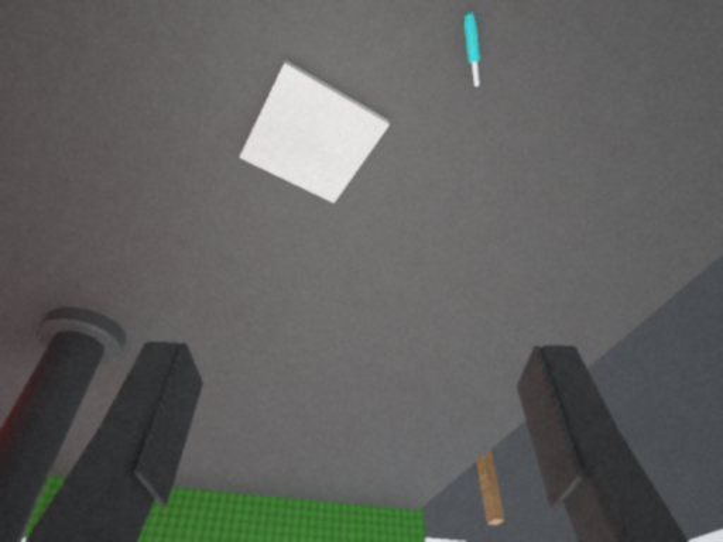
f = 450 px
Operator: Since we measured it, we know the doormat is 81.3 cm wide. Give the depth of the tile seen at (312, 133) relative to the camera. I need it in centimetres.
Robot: Somewhere near 34.2 centimetres.
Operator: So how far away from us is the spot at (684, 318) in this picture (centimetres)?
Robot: Approximately 192.6 centimetres.
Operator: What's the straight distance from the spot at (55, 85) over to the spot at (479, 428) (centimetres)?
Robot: Roughly 68.6 centimetres in a straight line.
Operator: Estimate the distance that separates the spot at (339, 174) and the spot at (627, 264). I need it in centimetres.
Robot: Straight line: 30.6 centimetres.
